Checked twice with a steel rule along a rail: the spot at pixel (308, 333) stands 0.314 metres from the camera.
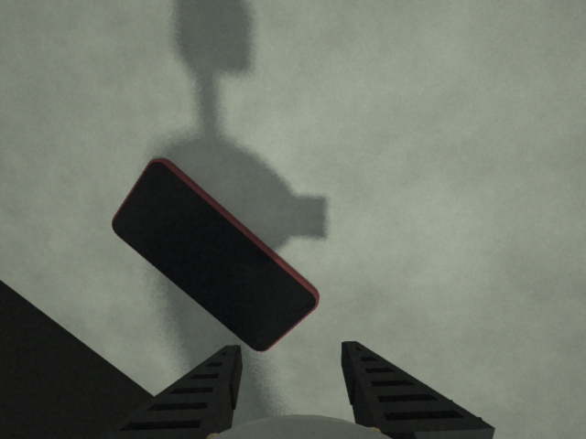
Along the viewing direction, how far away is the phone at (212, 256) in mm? 294 mm
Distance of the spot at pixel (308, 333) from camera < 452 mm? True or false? true
